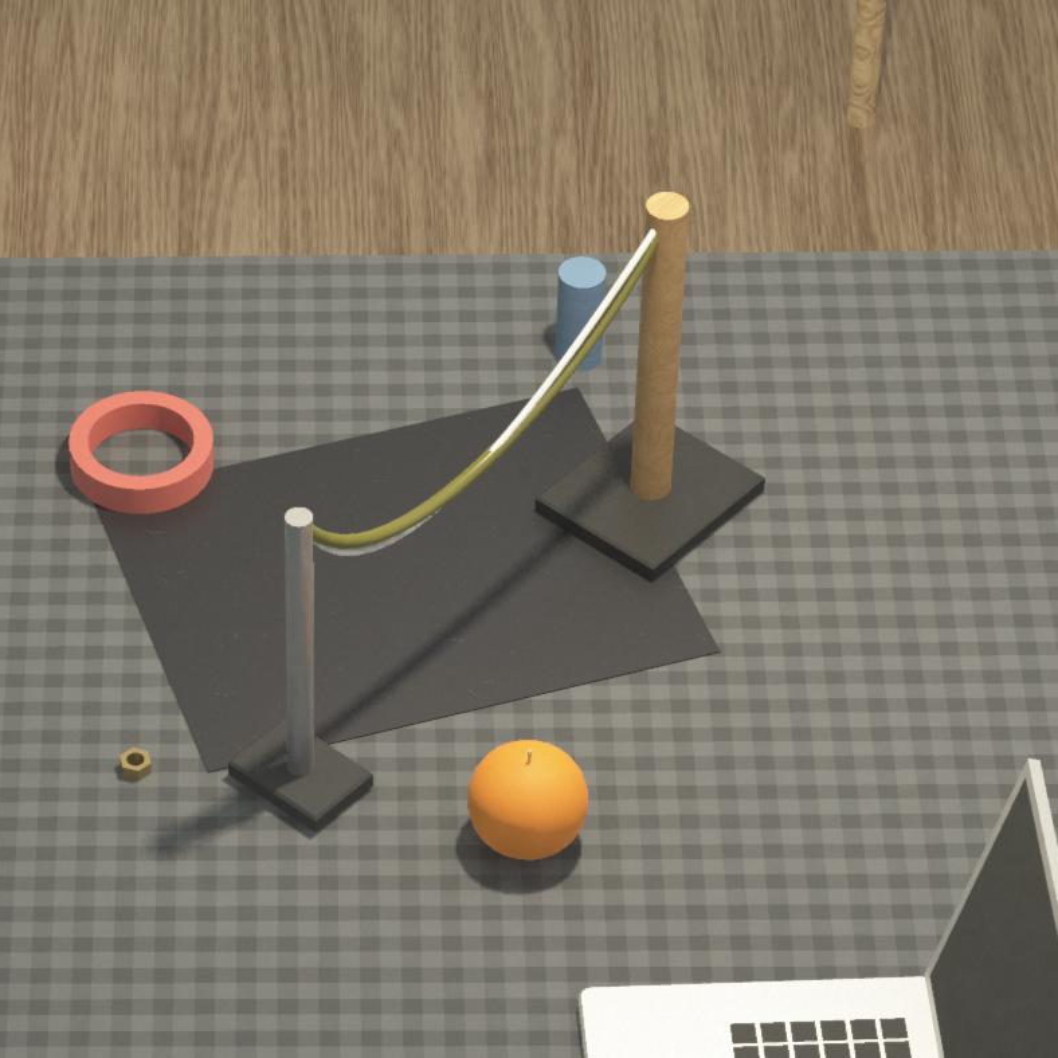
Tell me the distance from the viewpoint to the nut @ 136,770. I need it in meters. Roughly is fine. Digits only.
3.3
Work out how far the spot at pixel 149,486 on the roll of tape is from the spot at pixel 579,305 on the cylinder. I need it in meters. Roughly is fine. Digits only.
0.3
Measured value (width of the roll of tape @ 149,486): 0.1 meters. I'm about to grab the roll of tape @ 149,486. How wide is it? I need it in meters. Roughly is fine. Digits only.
0.1
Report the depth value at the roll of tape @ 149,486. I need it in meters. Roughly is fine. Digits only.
3.5
